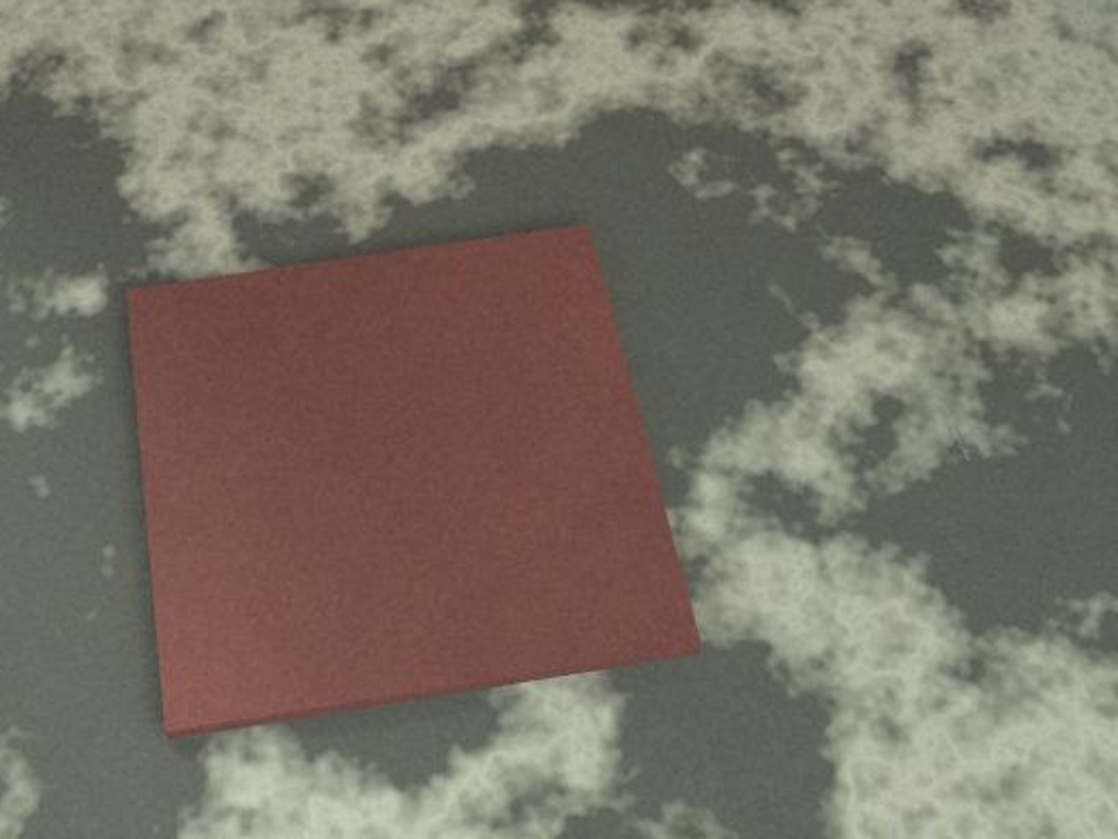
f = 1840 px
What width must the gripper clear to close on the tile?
I'd say 7.5 cm.
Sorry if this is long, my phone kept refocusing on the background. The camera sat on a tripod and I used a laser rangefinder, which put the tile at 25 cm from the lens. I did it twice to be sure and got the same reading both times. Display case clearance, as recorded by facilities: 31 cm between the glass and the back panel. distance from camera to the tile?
From what you told me, 25 cm.
